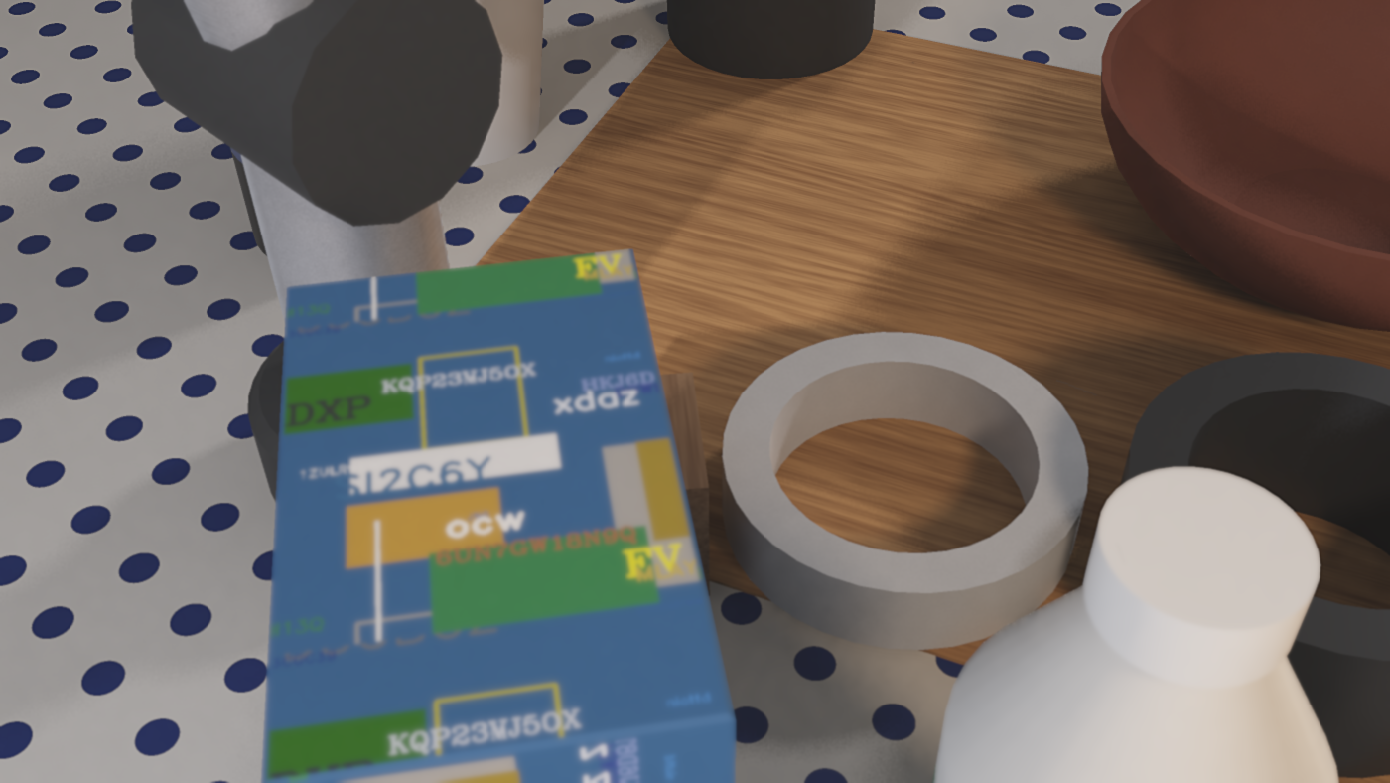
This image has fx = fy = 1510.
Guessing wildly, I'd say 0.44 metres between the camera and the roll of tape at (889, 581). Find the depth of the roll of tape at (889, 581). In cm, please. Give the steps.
Real span ≈ 10.0 cm
Edge pixels: (723, 490), (1086, 490)
Span in pixels = 1086 - 723 = 363 px
Depth = focal length * real span / span in pixels = 1510 * 10.0 / 363 = 41.6 cm
